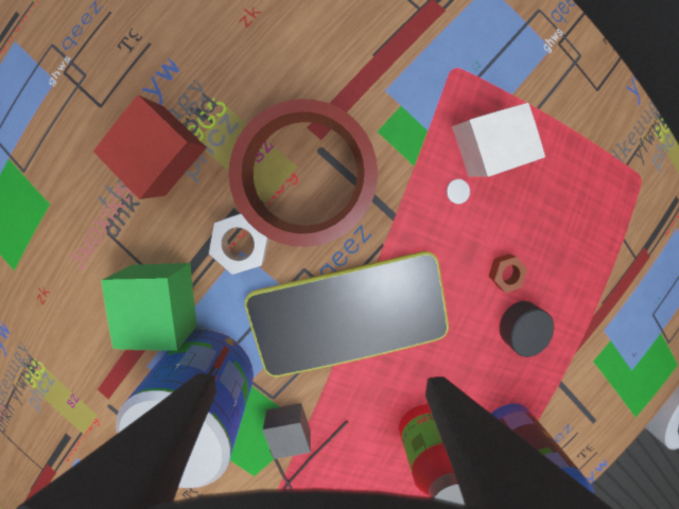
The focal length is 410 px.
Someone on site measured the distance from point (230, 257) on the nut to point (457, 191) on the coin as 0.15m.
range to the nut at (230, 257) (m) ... 0.25
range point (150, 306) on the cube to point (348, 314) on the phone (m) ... 0.12
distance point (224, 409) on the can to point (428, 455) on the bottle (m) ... 0.13
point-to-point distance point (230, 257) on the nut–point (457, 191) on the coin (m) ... 0.15
